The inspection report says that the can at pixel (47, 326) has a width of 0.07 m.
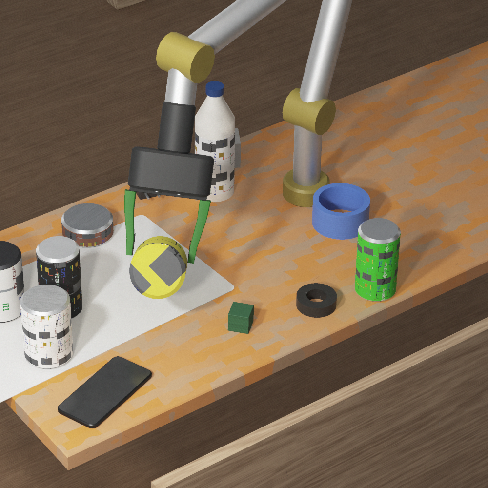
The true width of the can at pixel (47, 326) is 0.07 m.
